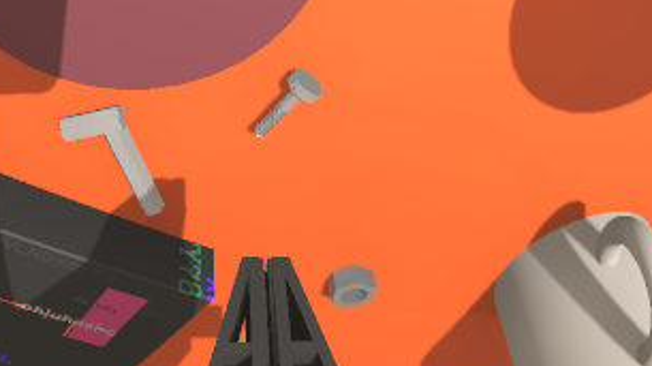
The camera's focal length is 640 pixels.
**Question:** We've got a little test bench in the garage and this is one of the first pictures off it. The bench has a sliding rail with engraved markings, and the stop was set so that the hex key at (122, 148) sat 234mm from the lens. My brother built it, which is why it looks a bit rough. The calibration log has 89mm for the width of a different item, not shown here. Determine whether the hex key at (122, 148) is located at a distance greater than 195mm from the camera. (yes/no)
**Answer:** Yes

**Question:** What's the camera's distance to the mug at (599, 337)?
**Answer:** 291mm

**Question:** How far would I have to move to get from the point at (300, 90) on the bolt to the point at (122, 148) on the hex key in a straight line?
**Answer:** 72mm

